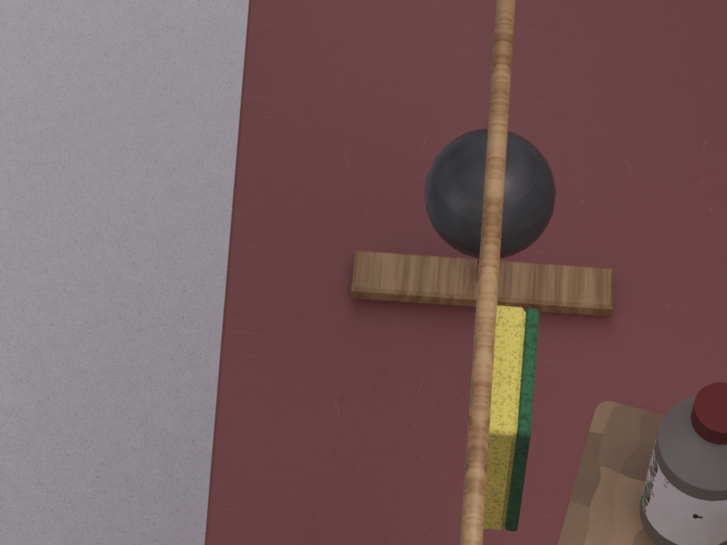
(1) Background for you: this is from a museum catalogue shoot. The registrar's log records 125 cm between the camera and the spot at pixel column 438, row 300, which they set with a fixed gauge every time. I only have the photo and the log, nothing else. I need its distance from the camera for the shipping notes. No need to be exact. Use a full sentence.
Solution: The distance from the camera to the spot at pixel column 438, row 300 is 125 cm.
